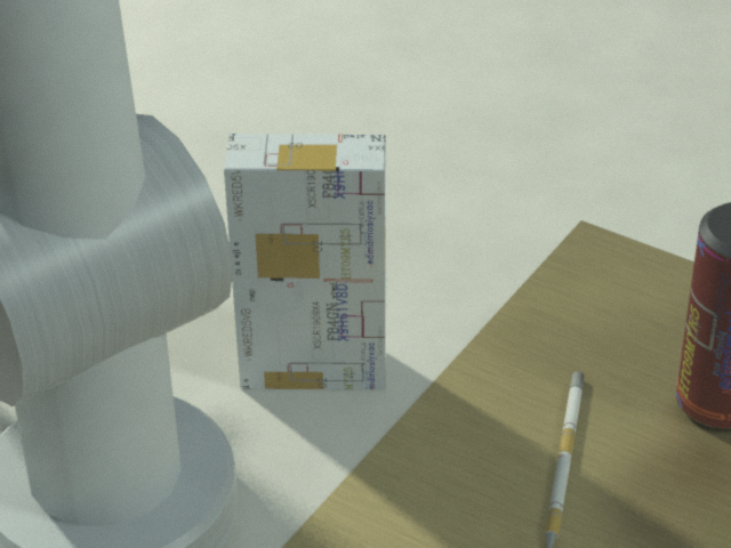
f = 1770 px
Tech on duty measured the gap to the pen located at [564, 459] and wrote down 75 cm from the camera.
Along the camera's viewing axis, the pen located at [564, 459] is 75 cm out.
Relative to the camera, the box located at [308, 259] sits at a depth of 74.6 cm.
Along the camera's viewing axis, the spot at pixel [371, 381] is 79 cm out.
